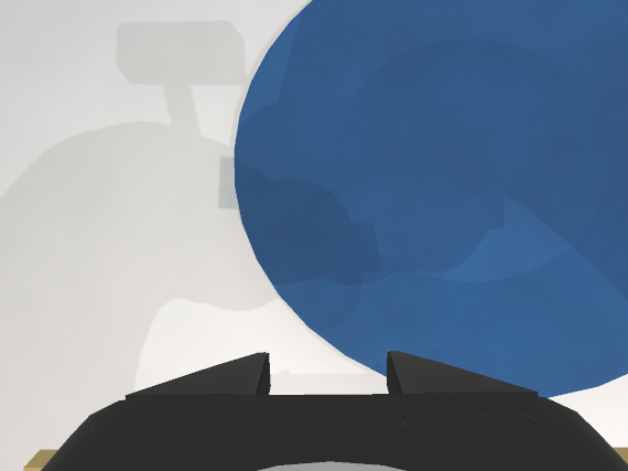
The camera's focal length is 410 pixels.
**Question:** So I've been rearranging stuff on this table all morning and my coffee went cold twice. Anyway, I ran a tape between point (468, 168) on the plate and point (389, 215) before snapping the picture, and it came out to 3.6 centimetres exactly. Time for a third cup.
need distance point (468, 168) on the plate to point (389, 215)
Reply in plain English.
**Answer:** 3.6 centimetres

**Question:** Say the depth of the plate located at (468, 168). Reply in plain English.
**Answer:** It's 16.2 centimetres away.

